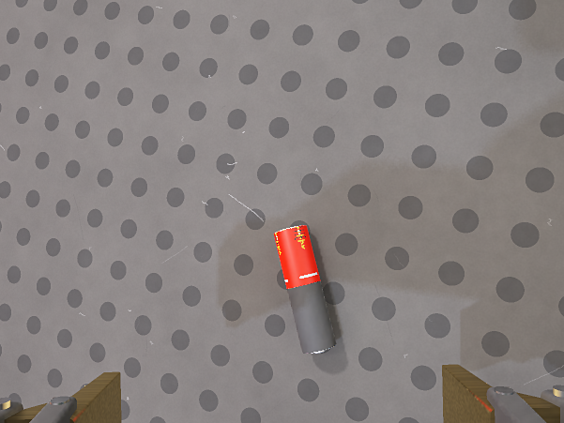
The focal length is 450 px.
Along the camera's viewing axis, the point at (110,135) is 23.1 cm out.
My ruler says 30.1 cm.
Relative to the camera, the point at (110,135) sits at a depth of 30.1 cm.
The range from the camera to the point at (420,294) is 23.5 cm.
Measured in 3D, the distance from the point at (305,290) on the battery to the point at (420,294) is 6 cm.
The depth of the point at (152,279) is 28.4 cm.
